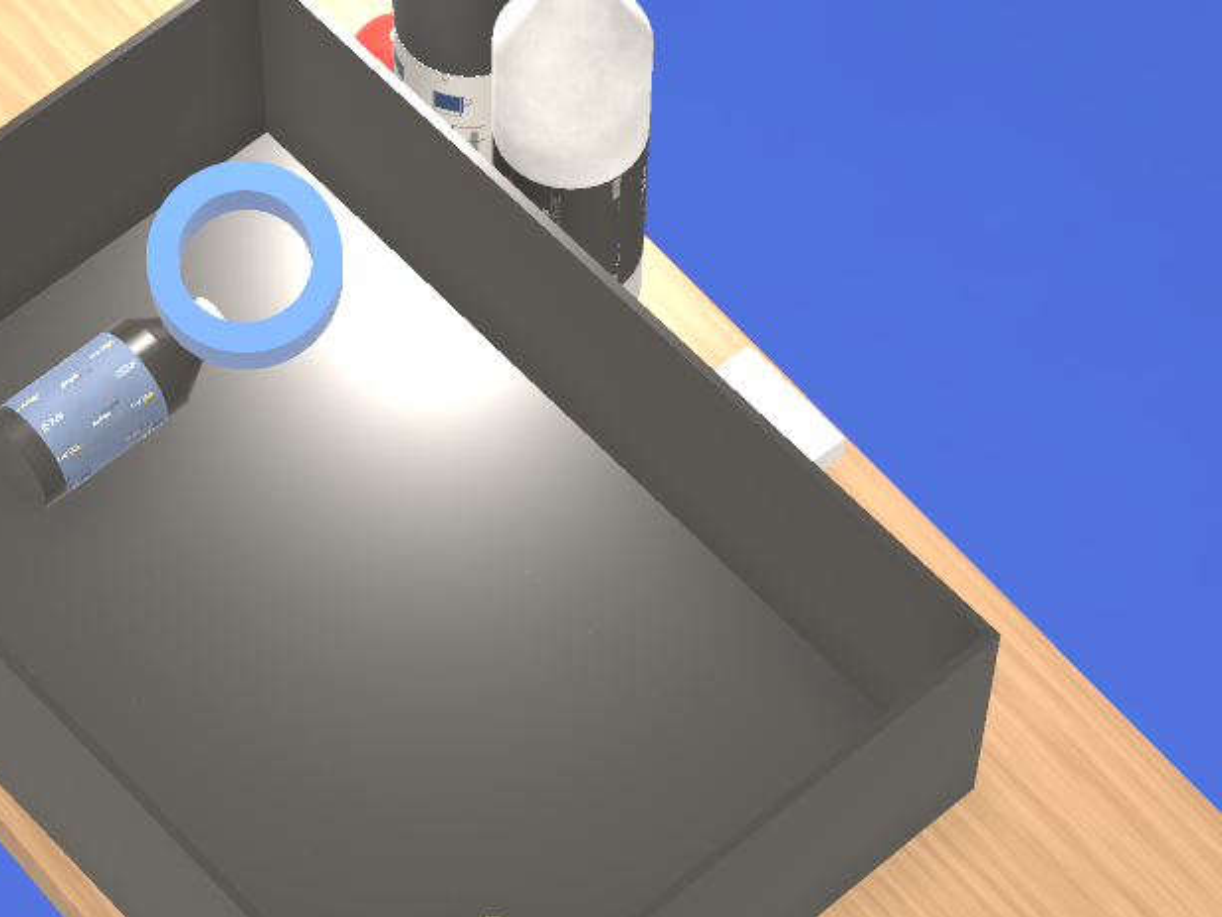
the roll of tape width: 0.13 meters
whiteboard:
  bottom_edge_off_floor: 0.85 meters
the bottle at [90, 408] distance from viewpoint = 3.38 meters
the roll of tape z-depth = 3.39 meters
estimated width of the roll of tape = 0.13 meters
